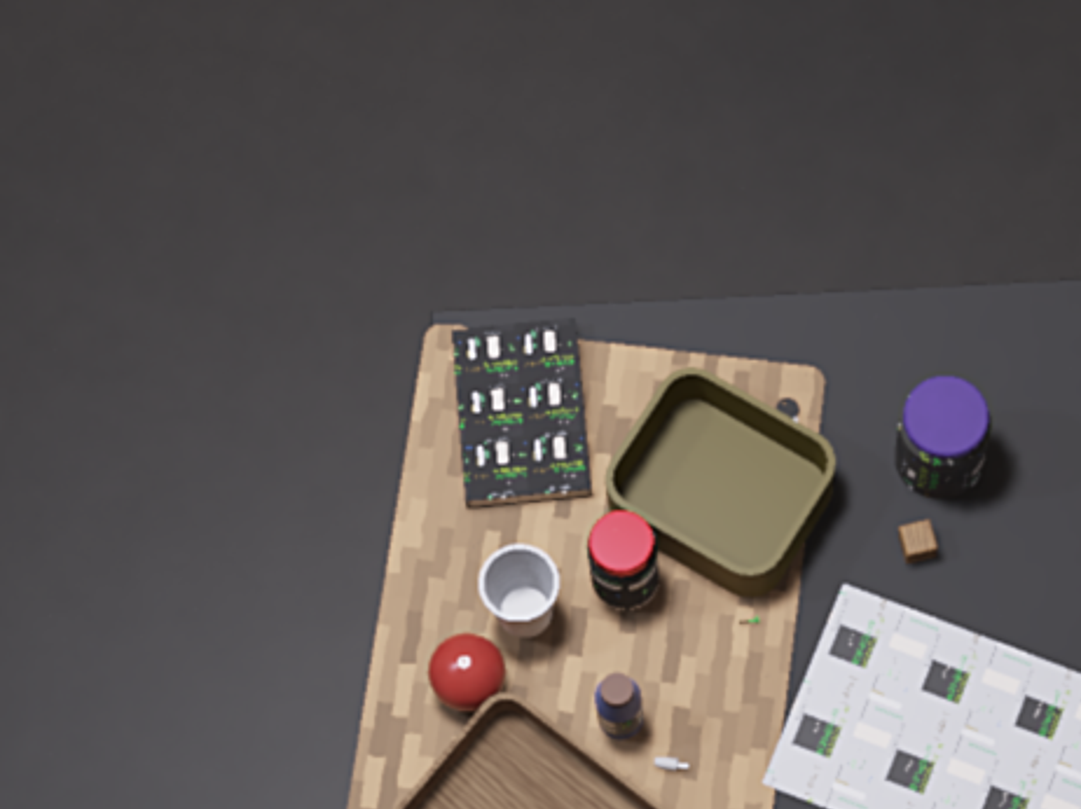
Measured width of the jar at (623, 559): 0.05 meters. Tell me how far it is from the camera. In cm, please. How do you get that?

Real size = 5.0 cm (as stated)
Edge pixels: (588, 562), (656, 557)
Size in pixels = sqrt((656 - 588)^2 + (562 - 557)^2) = 68 px
Focal length: about 3230 px
Depth = focal length * real size / size in pixels = 3230 * 5.0 / 68 = 237.5 cm
